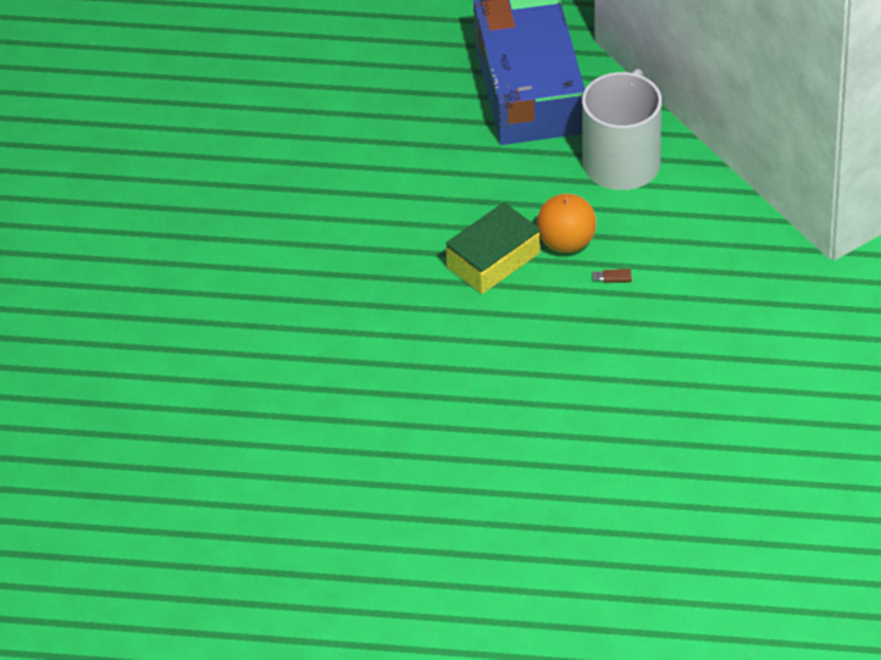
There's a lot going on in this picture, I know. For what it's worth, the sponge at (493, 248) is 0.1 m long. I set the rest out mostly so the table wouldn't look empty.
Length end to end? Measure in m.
It's 0.1 m long.
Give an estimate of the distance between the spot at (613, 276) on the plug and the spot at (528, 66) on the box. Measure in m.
Straight line: 0.3 m.
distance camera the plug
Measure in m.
4.2 m.
